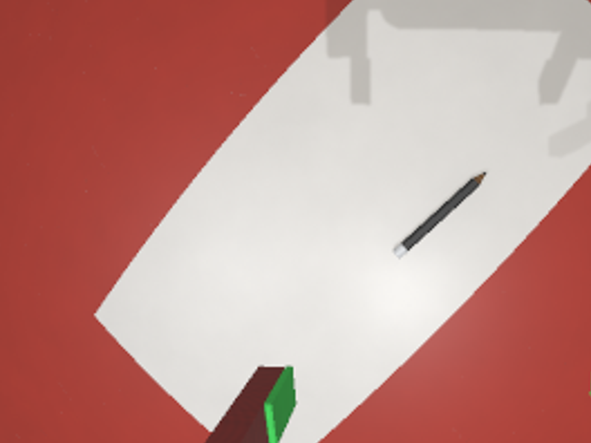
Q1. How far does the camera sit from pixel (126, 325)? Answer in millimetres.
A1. About 492 millimeters.

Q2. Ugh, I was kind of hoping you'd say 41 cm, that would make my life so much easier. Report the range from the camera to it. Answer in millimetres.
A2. 492 millimeters.

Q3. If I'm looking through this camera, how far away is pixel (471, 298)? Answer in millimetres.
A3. 407 millimeters or so.

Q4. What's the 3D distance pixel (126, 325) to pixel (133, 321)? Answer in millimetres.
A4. About 11 millimeters.

